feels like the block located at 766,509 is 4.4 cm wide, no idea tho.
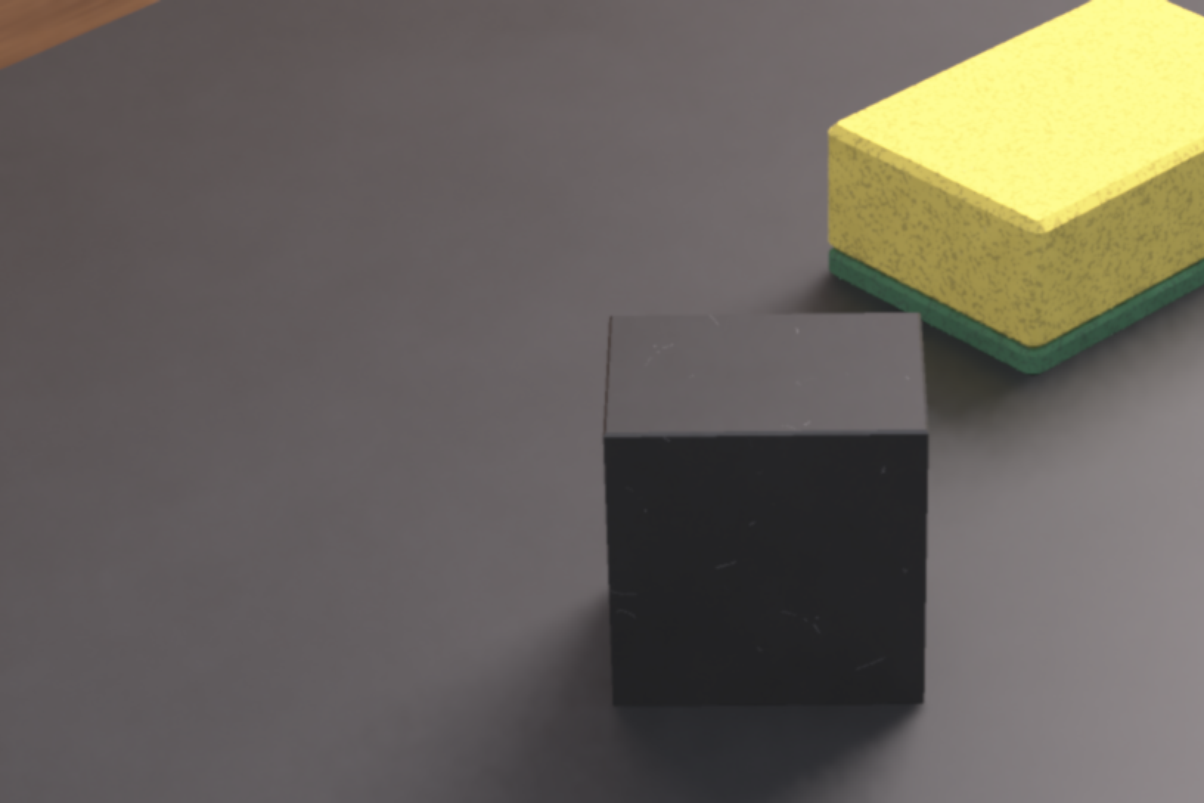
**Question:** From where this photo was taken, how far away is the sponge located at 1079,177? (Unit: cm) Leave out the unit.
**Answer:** 84

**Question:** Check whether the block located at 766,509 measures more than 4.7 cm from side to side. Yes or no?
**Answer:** yes

